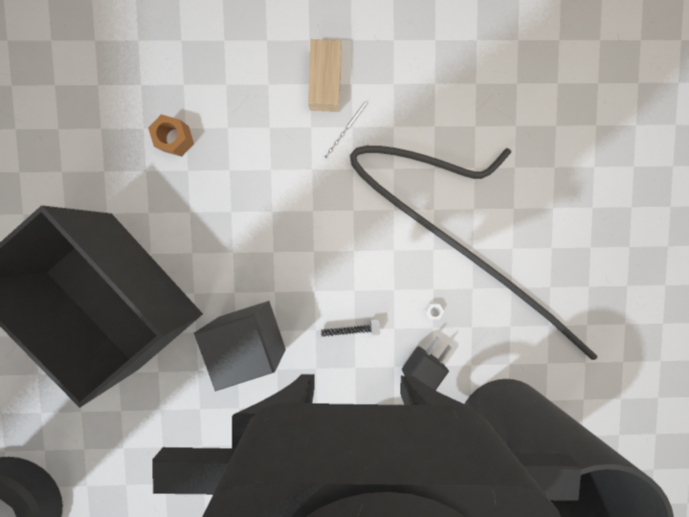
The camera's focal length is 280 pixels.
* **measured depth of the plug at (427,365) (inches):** 8.9
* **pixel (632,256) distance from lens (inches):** 9.7
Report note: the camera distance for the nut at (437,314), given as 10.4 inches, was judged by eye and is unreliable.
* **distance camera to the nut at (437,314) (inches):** 9.6
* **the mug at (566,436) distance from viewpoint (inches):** 7
